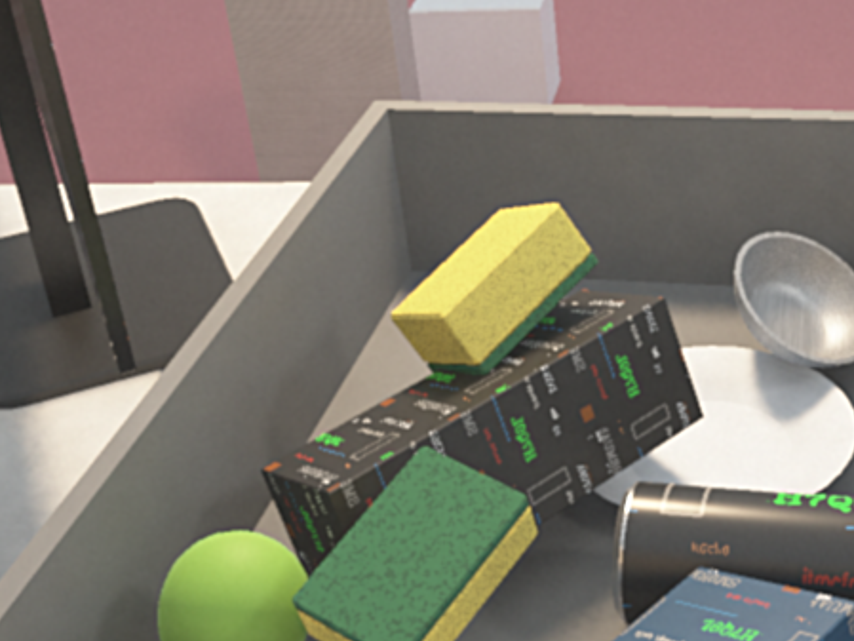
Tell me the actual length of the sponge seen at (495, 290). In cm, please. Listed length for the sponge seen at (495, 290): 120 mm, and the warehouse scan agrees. 12 centimeters
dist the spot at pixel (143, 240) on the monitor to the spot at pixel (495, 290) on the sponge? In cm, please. ~50.7 centimeters
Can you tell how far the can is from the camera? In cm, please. ~83.3 centimeters
